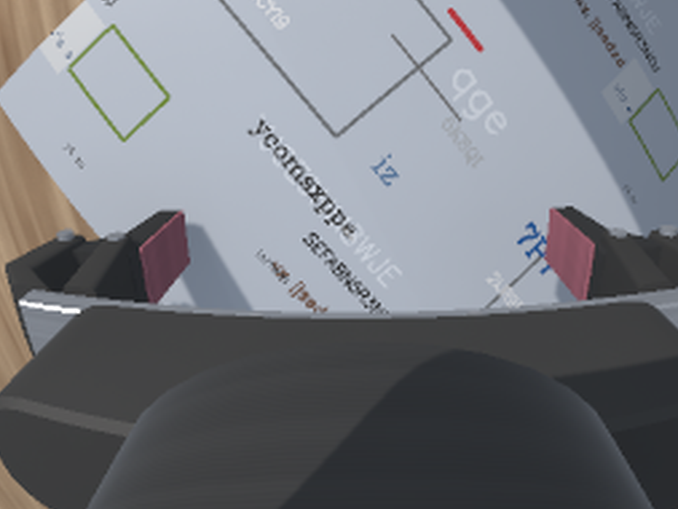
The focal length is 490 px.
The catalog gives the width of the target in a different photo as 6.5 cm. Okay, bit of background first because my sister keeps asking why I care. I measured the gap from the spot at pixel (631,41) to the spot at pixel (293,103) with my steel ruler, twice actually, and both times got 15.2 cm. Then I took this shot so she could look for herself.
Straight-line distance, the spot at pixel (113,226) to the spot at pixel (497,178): 15.1 cm.
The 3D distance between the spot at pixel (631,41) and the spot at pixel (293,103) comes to 15.2 cm.
